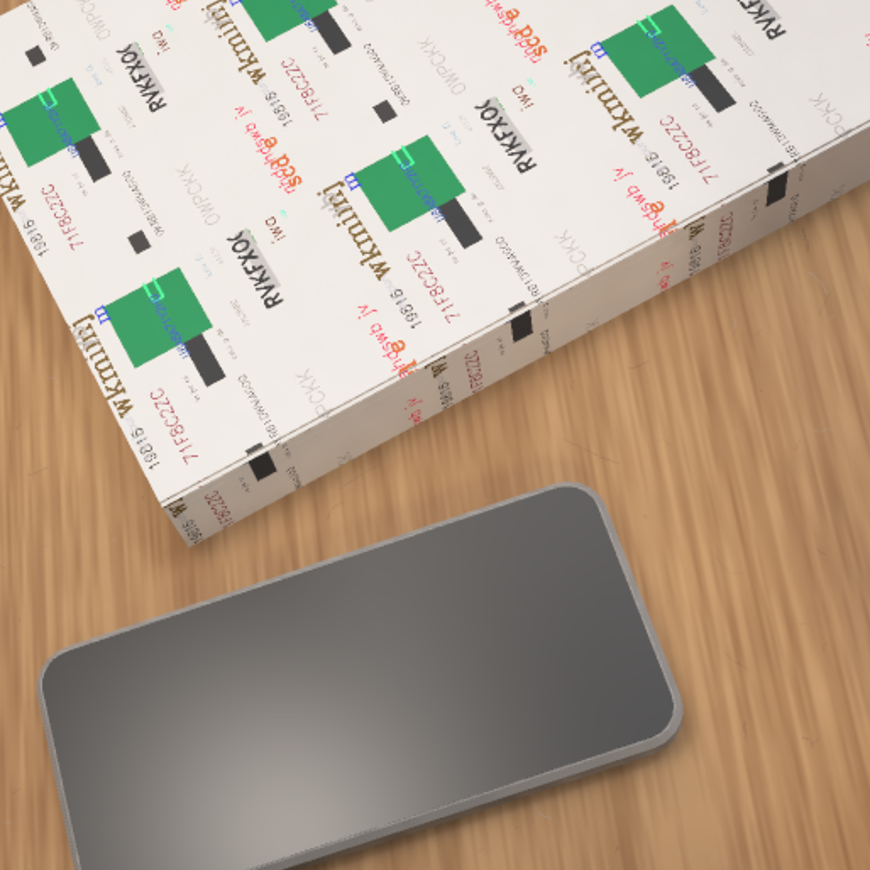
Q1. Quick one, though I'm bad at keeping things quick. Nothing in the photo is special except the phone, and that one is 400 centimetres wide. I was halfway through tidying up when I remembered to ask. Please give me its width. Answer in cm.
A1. 400 centimetres can't be right. It looks like about 6.8 centimetres.

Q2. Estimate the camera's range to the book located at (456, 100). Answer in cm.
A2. About 40.3 centimetres from the camera.

